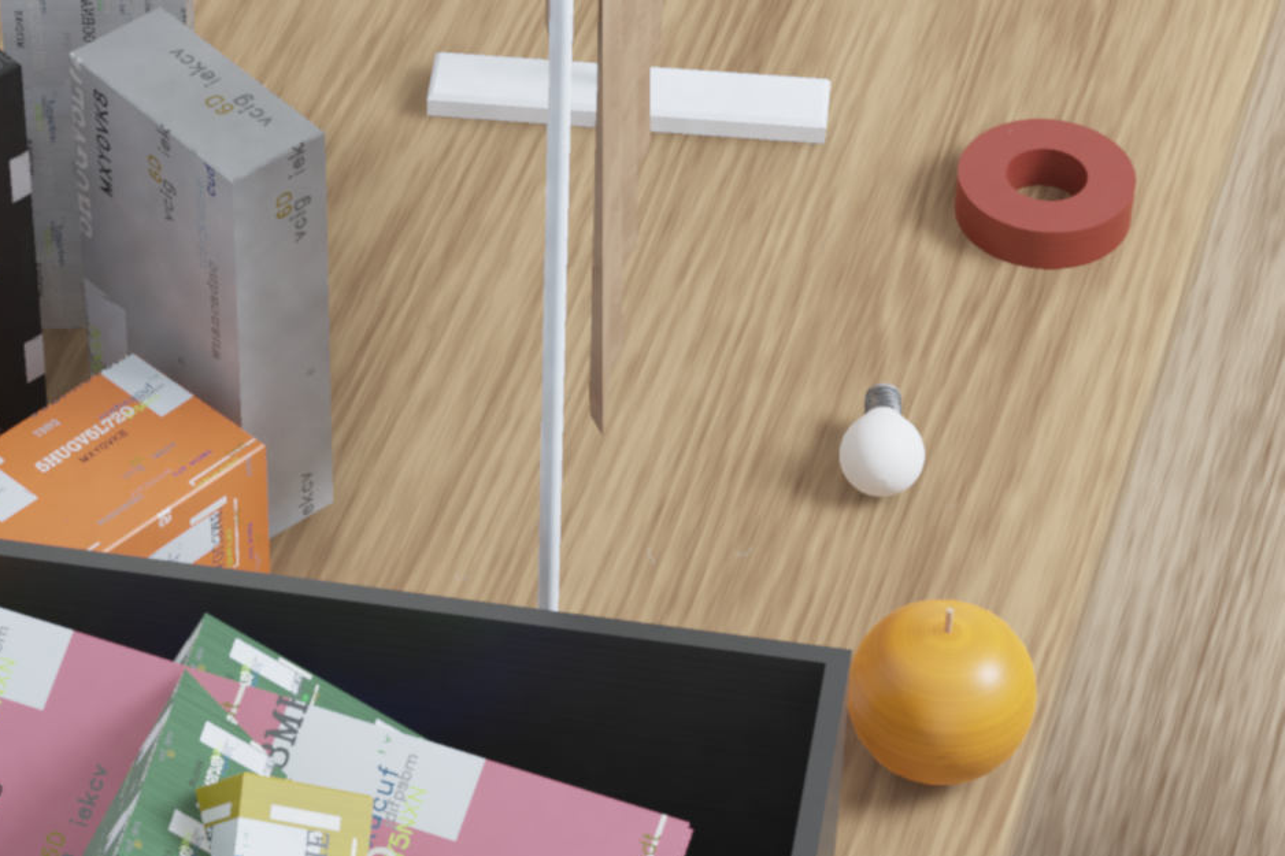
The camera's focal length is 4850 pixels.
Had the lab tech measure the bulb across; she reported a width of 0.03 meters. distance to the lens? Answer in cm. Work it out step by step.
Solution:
Physical size ≈ 3.0 cm (as stated)
Opposite edges: (852, 426), (922, 461)
Size in the image = sqrt((922 - 852)^2 + (461 - 426)^2) = 78 px
Depth = focal length * physical size / size in the image = 4850 * 3.0 / 78 = 186.5 cm
